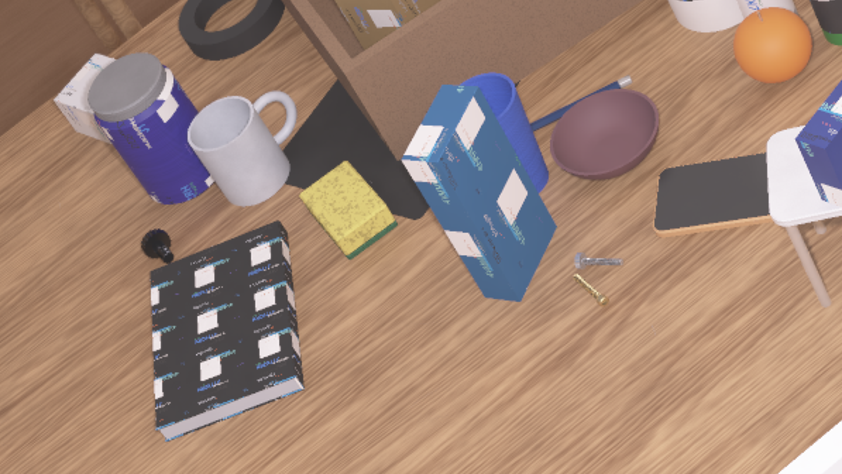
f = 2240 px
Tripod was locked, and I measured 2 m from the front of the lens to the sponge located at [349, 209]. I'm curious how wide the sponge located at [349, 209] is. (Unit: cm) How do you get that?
Distance from the camera = 200.0 cm (from the question)
Opposite edges: (323, 229), (372, 191)
Span in pixels = √((372 - 323)² + (229 - 191)²) = 62 px
True span = distance from the camera × span in pixels / focal length = 200.0 × 62 / 2240 = 5.5 cm
